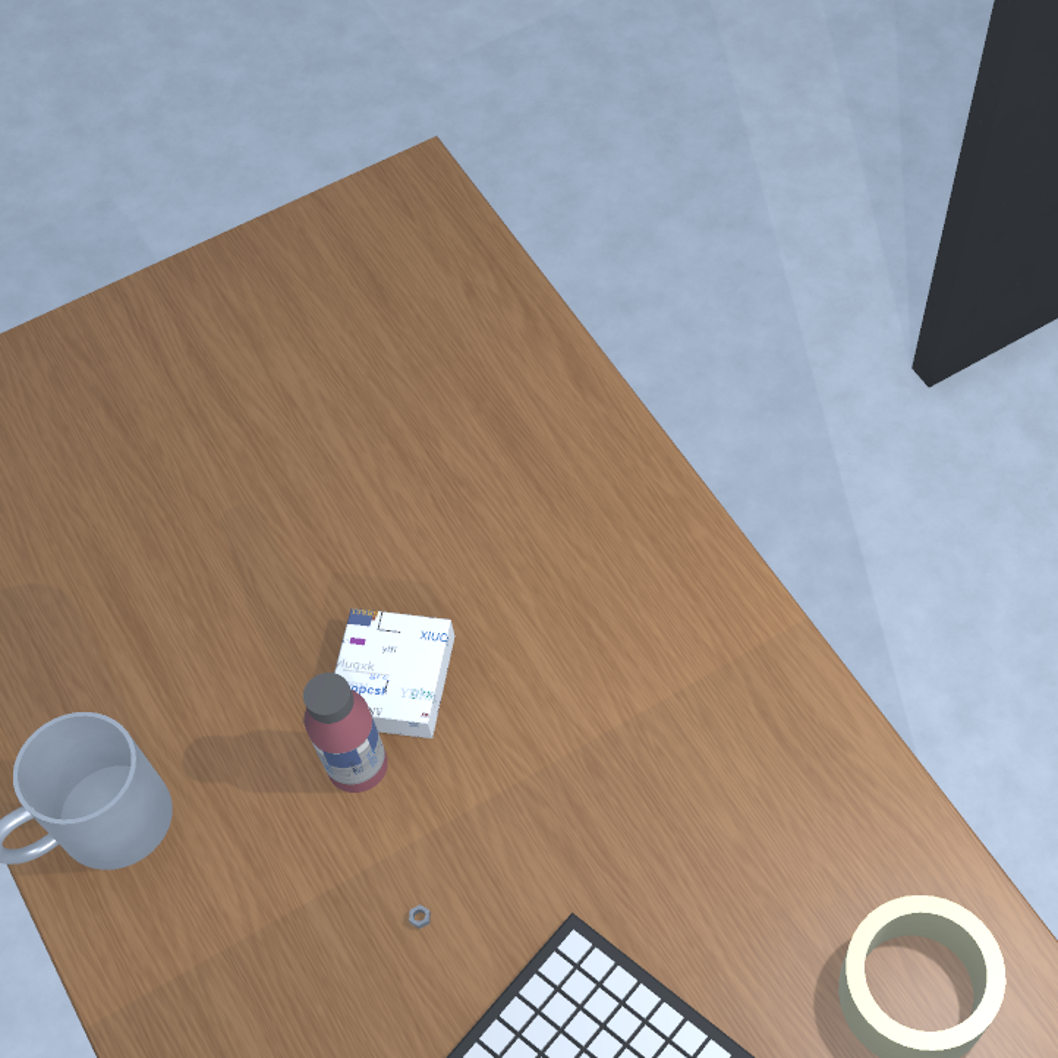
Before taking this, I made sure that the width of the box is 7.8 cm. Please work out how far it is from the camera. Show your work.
True size = 7.8 cm (as stated)
Opposite edges: (339, 659), (444, 682)
Size in pixels = √((444 - 339)² + (682 - 659)²) = 107 px
Focal length ≈ 1580 px
Distance = focal length · true size / size in pixels = 1580 · 7.8 / 107 = 115.2 cm
